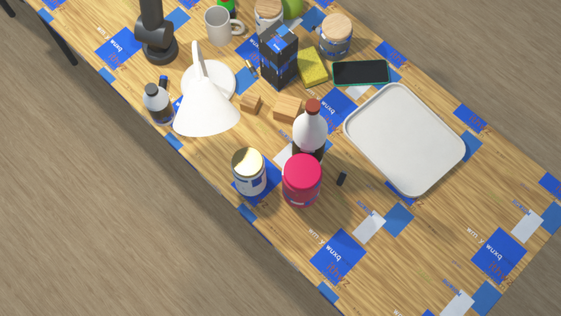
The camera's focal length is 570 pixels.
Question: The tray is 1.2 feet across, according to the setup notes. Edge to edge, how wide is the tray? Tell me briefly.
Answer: It's 1.2 feet, as stated.

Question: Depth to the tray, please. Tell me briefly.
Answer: 6.3 feet.

